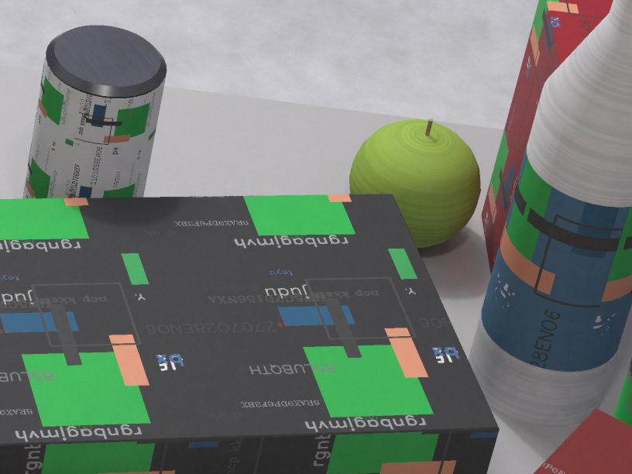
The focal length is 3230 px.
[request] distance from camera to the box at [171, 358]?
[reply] 1.65 meters
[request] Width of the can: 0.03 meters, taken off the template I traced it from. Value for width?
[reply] 0.03 meters
